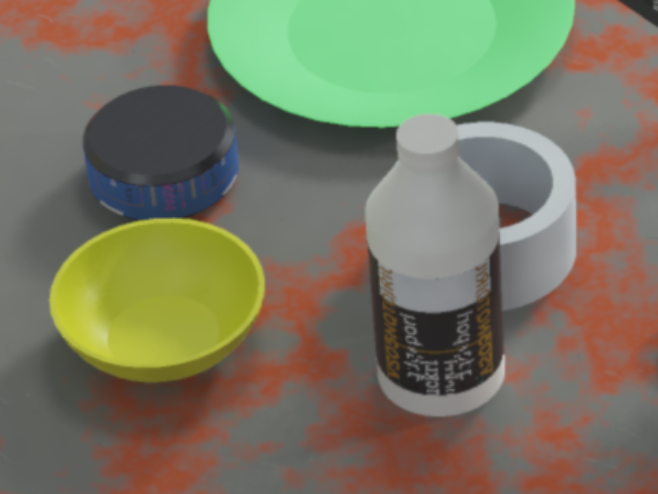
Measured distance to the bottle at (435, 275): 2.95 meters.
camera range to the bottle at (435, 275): 2.95 meters.
